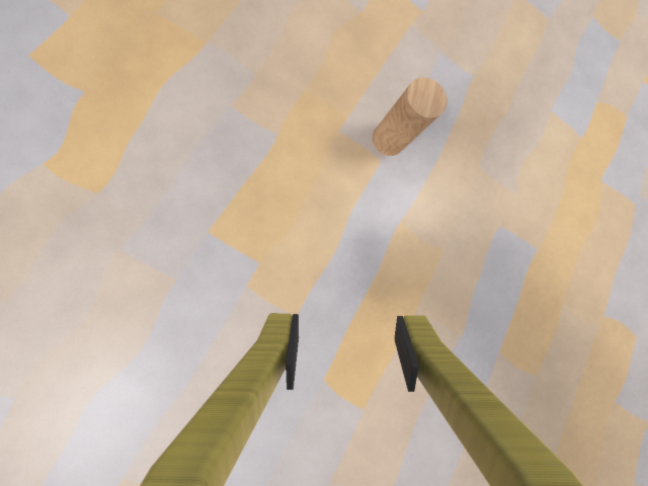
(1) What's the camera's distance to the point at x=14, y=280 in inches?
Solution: approx. 10.2 in
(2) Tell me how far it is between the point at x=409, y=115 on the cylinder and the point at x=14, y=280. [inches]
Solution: approx. 12.8 in
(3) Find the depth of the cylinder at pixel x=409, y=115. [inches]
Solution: approx. 10.9 in
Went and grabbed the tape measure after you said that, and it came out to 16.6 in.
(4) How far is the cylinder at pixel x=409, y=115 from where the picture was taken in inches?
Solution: 16.6 in
